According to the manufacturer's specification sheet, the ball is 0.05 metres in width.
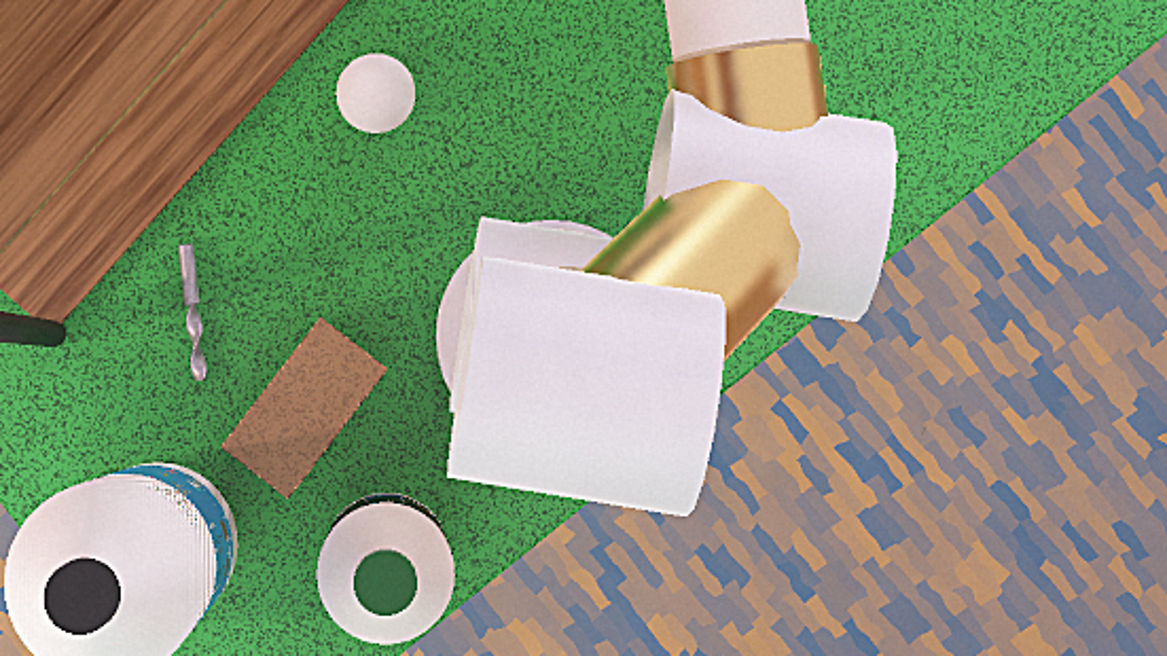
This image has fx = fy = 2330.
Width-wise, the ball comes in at 0.05 metres.
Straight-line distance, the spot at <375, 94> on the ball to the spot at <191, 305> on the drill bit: 0.19 metres.
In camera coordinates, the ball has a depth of 1.52 metres.
